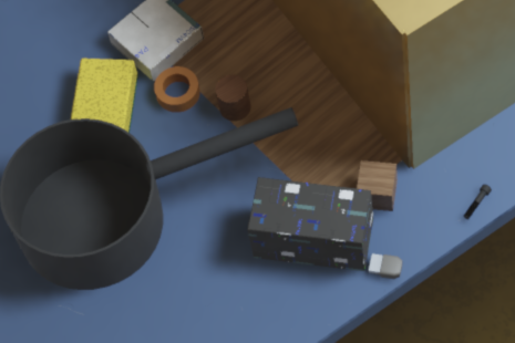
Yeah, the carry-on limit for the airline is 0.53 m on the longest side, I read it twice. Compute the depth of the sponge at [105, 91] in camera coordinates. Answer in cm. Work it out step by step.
Physical span: about 6.9 cm
Edges: (77, 87), (134, 97)
Span in the image = sqrt((134 - 77)^2 + (97 - 87)^2) = 58 px
Focal length: about 1940 px
Depth = focal length * physical span / span in the image = 1940 * 6.9 / 58 = 230.8 cm
